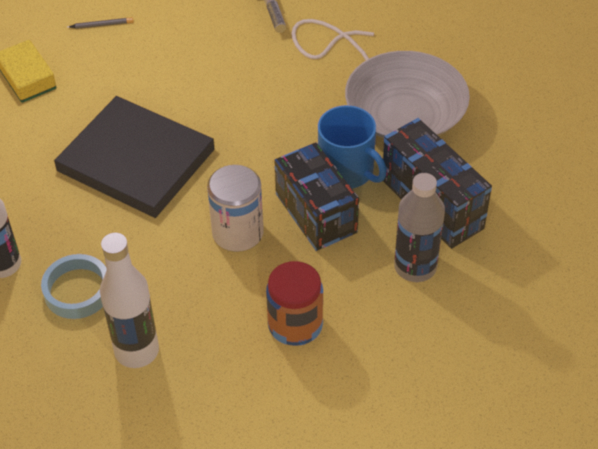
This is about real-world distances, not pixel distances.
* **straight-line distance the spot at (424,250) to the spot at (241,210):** 0.25 meters
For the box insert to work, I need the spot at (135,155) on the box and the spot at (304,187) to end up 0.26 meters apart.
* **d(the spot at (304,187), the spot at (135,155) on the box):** 0.28 meters
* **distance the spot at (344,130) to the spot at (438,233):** 0.27 meters
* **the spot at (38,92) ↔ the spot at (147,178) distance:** 0.27 meters
